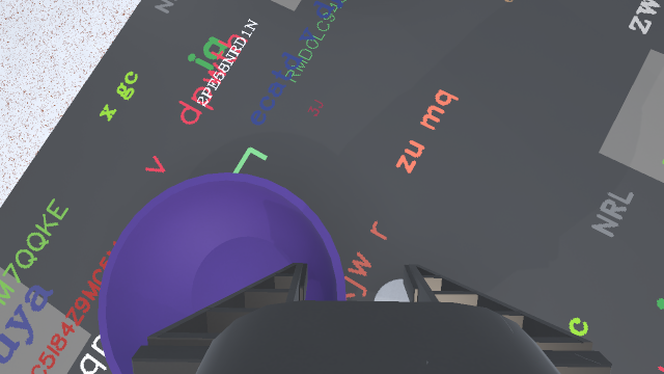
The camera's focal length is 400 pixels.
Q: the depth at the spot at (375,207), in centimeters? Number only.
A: 17.4
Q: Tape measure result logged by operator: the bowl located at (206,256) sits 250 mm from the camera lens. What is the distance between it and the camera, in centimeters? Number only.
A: 25
